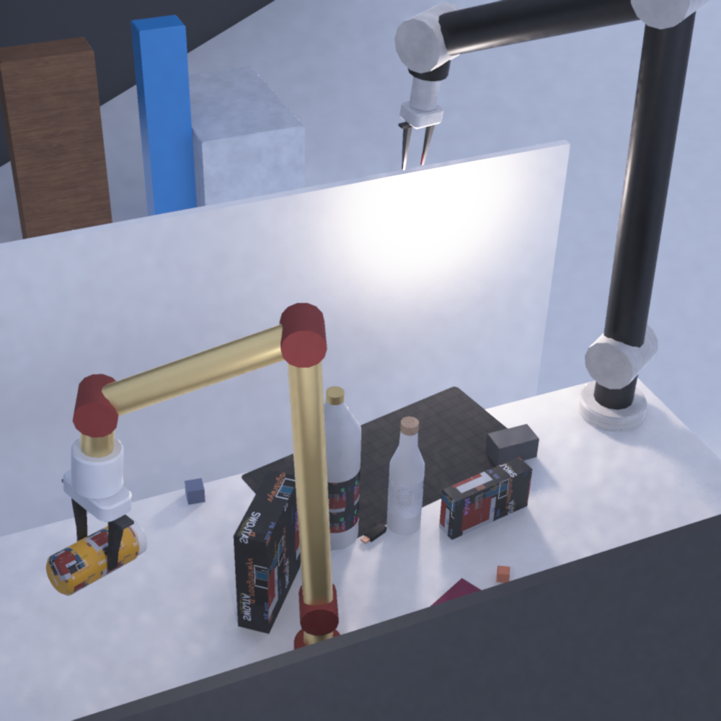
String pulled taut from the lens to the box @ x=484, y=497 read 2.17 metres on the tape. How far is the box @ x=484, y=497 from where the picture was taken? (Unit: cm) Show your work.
Distance ≈ 217.0 cm (from the question)
So the depth is 217.0 cm.
